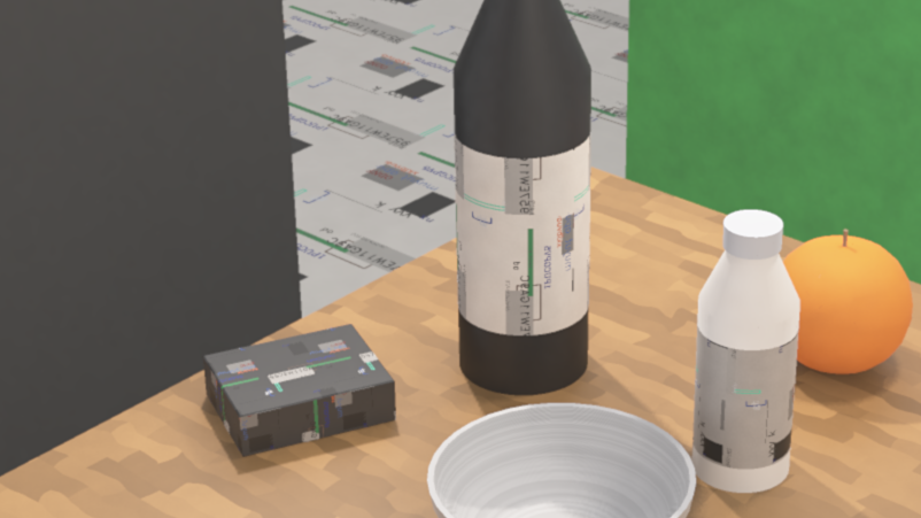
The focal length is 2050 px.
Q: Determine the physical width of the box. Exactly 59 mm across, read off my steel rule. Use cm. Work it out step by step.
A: Actual size ≈ 5.9 cm (given)
So the width is 5.9 cm.
